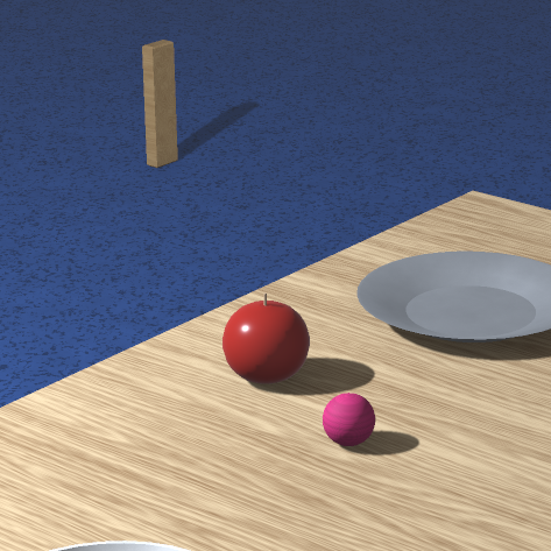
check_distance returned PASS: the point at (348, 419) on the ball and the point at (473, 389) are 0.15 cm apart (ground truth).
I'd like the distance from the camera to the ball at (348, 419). 1.41m
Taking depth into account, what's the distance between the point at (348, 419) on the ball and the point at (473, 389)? 0.15 cm can't be right. It looks like about 0.15m.
